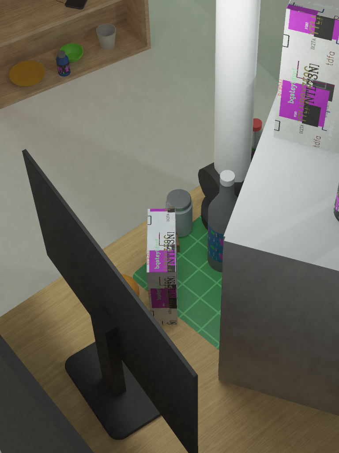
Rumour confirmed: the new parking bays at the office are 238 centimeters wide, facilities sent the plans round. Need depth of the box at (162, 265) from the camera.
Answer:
roughly 181 centimeters
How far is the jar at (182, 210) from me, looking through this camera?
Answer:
roughly 202 centimeters
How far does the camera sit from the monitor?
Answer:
roughly 167 centimeters
